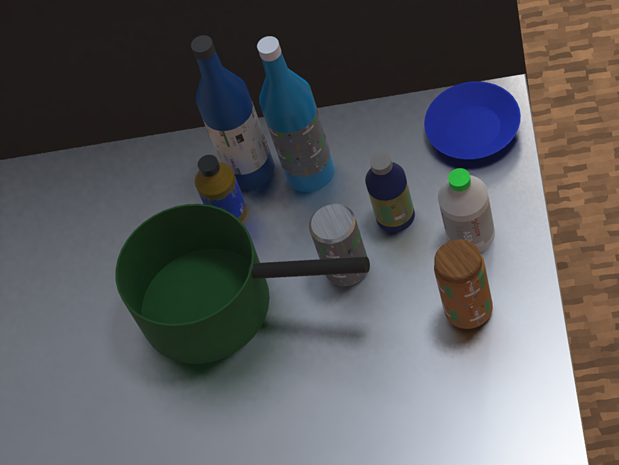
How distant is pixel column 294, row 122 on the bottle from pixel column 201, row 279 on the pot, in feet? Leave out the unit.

0.9

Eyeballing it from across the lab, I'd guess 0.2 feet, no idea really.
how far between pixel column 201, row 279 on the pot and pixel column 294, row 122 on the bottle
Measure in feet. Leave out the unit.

0.9

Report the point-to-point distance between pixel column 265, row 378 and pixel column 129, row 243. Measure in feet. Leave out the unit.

0.9

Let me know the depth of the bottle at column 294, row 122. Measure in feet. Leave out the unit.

7.5

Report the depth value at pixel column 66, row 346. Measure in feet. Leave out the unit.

7.8

